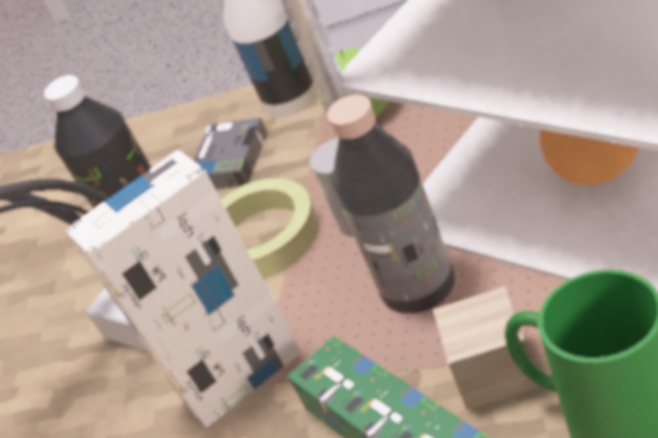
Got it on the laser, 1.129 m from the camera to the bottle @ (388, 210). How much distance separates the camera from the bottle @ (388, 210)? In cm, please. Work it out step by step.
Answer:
Depth ≈ 112.9 cm (from the question)
Answer: 112.9 cm
